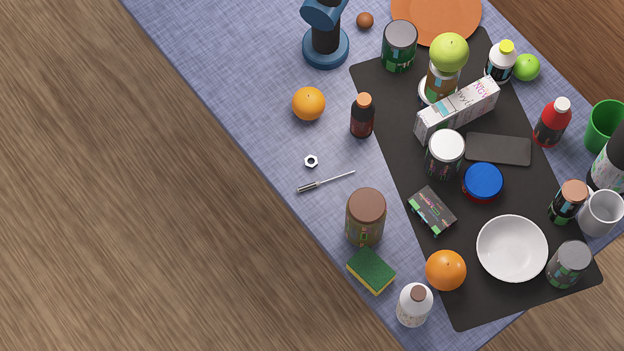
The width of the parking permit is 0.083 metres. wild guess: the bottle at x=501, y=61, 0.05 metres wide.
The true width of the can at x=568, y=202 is 0.05 metres.
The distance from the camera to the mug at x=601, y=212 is 2.02 metres.
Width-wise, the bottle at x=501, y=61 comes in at 0.06 metres.
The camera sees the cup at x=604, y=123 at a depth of 2.07 metres.
